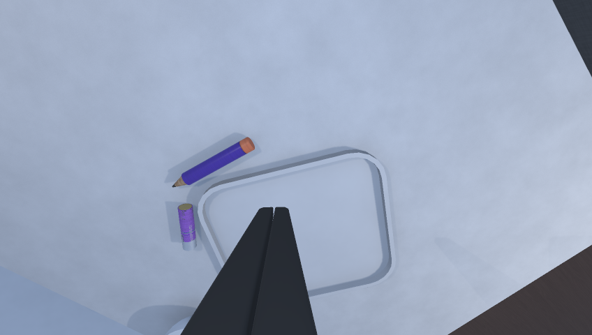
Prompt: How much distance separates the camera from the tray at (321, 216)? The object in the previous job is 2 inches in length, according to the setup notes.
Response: 13.6 inches

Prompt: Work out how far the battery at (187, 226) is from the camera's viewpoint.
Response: 12.8 inches

